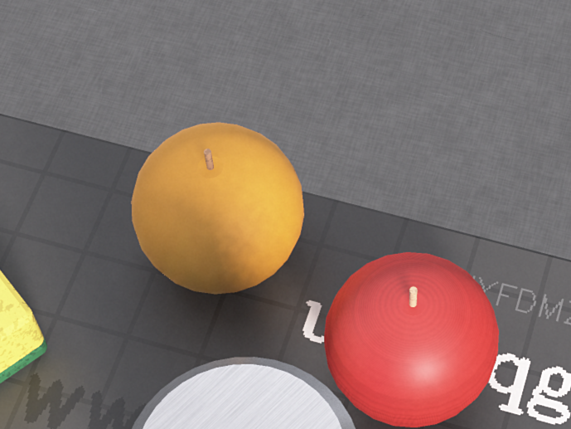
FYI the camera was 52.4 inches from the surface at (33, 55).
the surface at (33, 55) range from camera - 52.4 inches.
